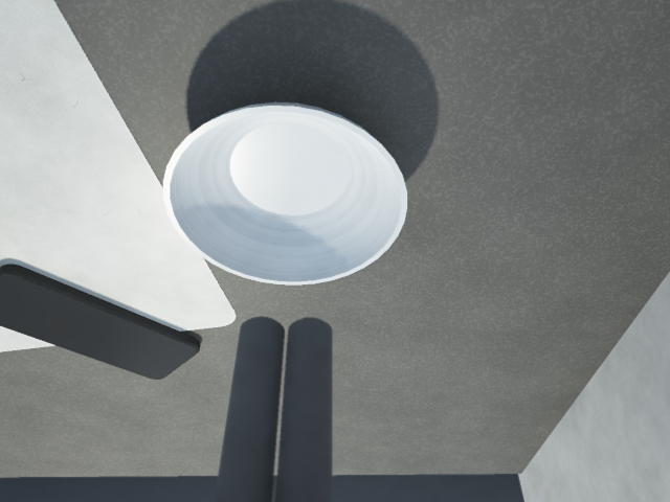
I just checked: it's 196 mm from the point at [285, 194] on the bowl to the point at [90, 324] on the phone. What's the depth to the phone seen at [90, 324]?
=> 384 mm.
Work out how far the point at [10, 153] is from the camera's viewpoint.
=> 278 mm.
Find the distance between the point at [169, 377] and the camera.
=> 460 mm.
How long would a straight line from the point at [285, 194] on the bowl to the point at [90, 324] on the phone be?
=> 196 mm.
